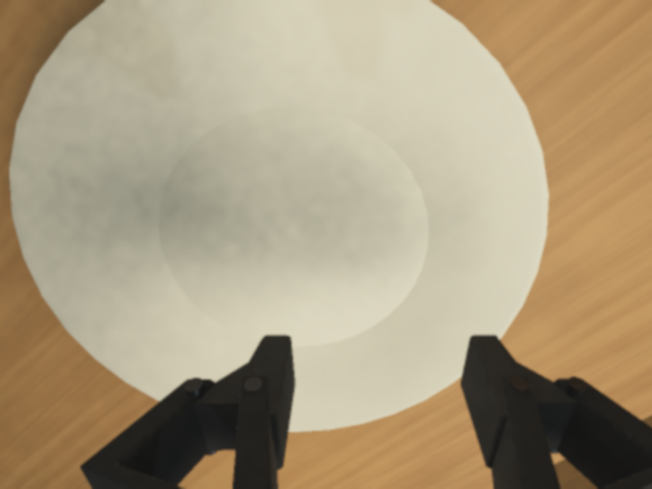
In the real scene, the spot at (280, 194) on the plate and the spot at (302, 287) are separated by 4.6 centimeters, point to point.
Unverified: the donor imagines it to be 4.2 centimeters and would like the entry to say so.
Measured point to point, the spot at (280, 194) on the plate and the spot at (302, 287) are 4.6 centimeters apart.
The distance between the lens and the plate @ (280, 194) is 16.1 centimeters.
